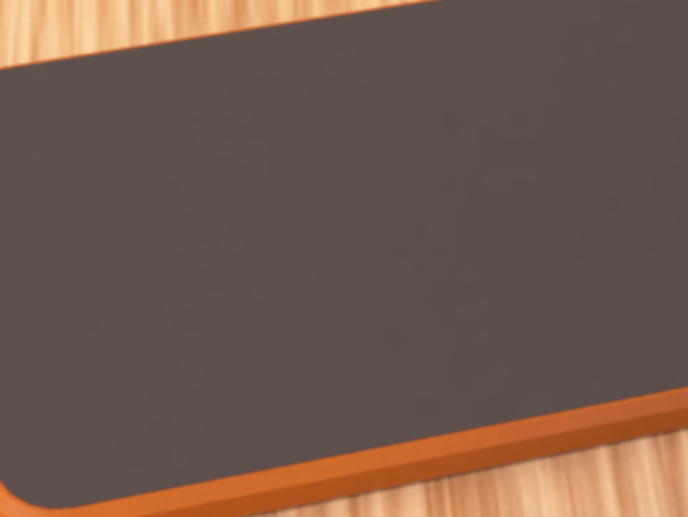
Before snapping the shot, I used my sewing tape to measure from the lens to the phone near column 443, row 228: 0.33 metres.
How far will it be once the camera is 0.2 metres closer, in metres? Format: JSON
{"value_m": 0.13}
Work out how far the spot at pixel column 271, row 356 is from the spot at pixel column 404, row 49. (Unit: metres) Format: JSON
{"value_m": 0.071}
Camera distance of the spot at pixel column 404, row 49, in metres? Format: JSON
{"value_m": 0.354}
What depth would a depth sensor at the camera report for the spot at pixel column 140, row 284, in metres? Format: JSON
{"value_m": 0.323}
